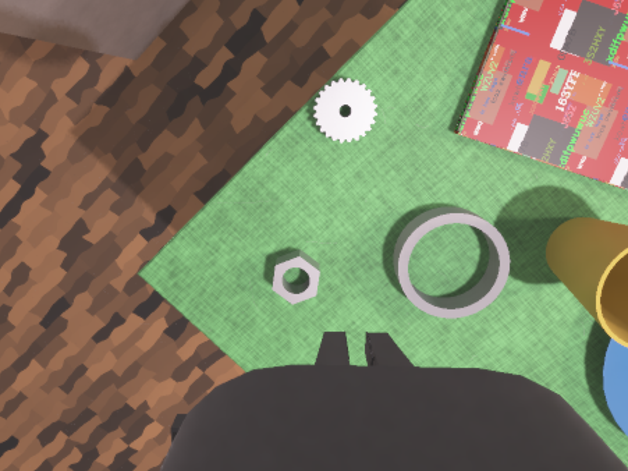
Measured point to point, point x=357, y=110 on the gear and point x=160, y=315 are 104.5 cm apart.
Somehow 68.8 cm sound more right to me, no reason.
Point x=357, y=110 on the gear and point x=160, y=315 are 104.5 cm apart.
